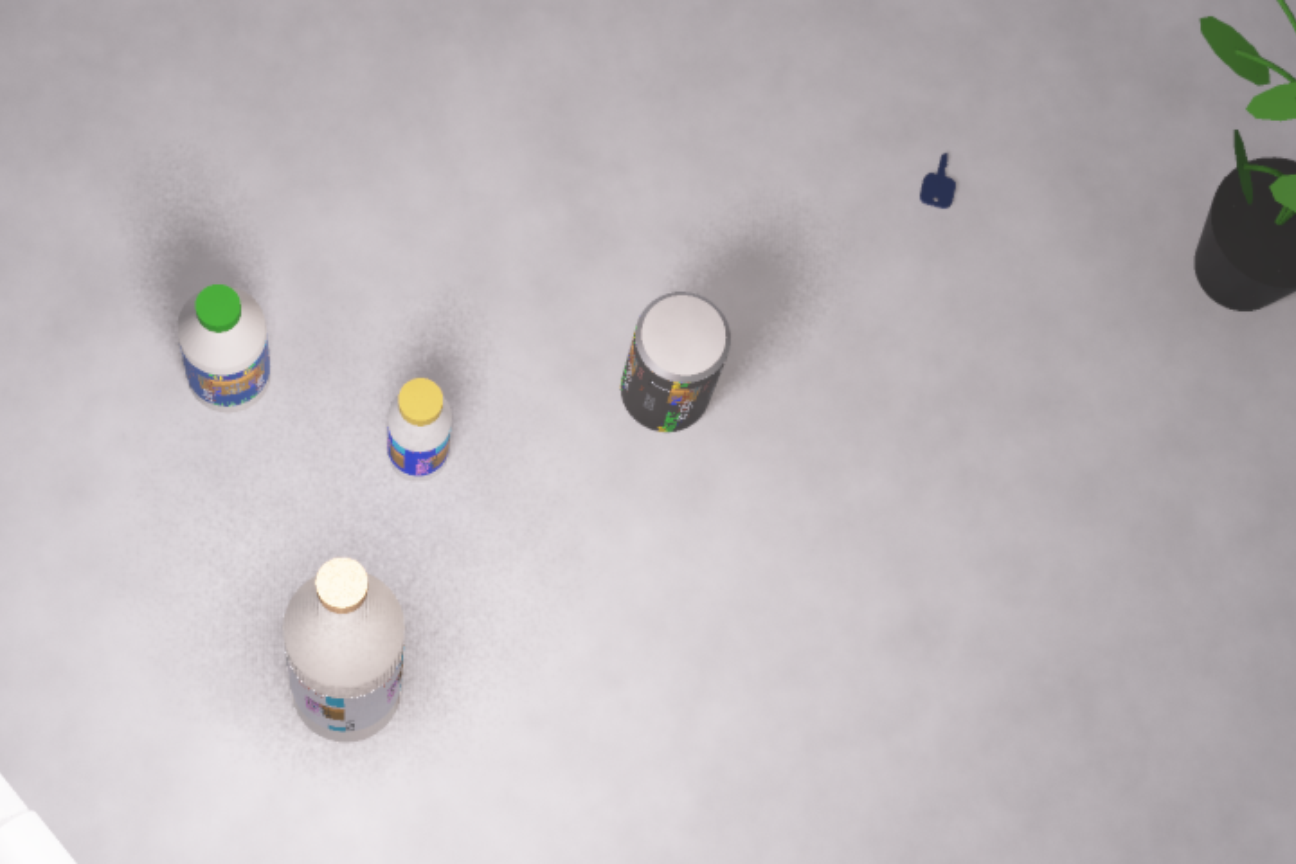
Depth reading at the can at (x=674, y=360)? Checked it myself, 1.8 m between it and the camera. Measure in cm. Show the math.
Depth ≈ 180.0 cm (given)
There's nothing to calculate: the depth is 180.0 cm.
